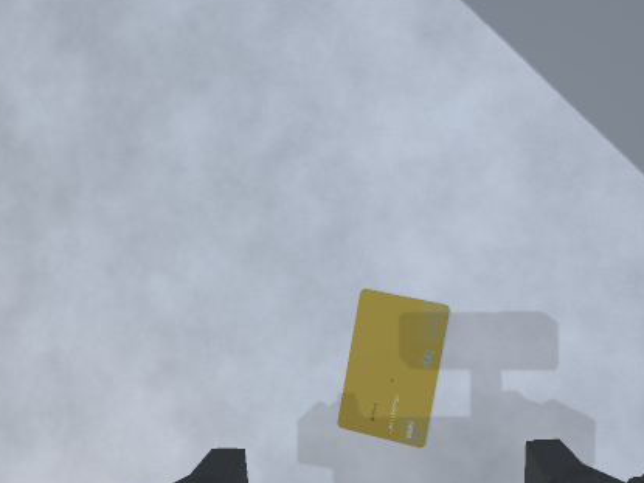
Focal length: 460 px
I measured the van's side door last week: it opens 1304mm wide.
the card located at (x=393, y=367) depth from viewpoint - 267mm.
